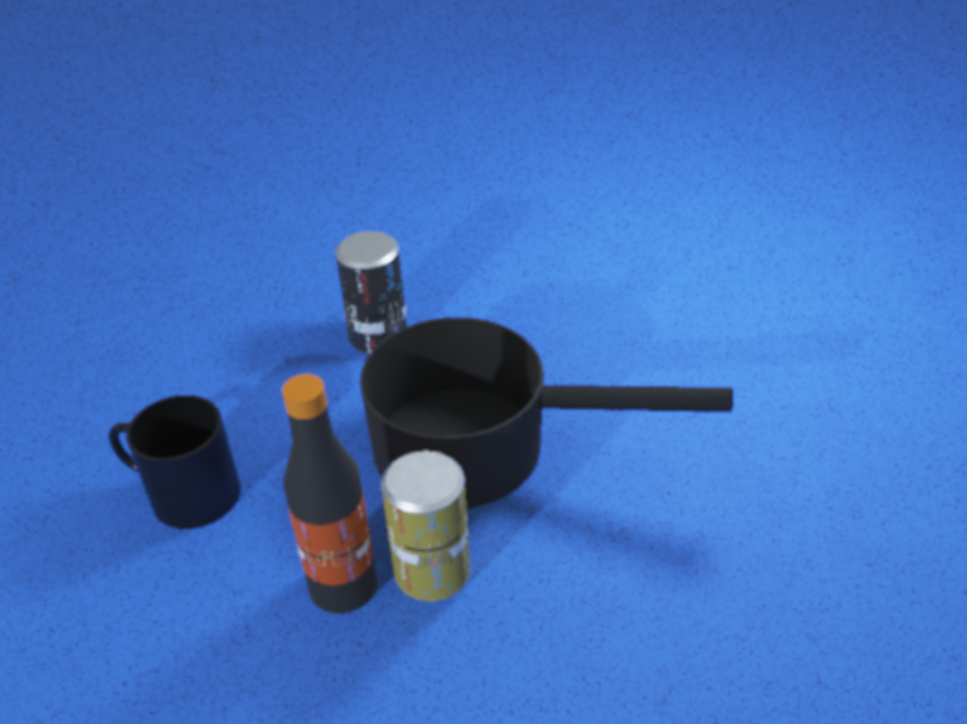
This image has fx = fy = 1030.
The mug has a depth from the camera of 91 cm.
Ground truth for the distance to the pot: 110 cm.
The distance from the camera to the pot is 110 cm.
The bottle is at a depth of 80.7 cm.
